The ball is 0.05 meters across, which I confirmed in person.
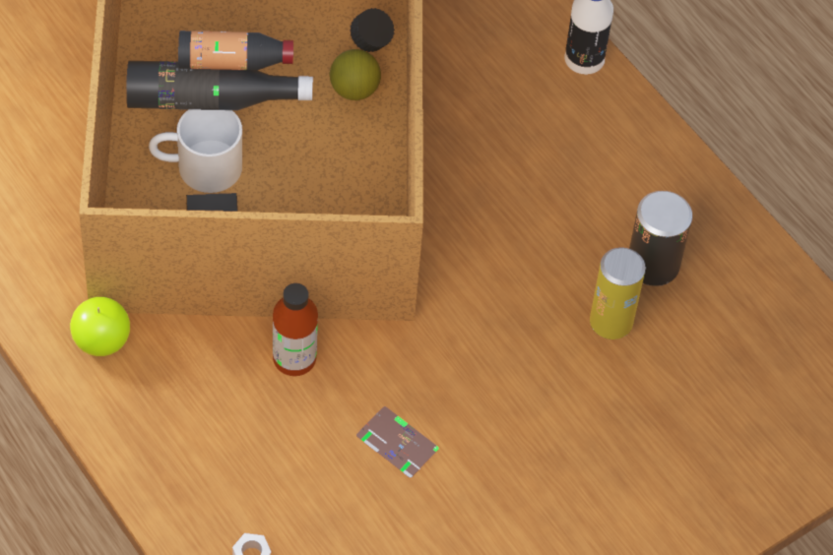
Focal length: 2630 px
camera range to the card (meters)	2.43
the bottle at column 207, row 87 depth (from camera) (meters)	2.53
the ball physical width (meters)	0.05
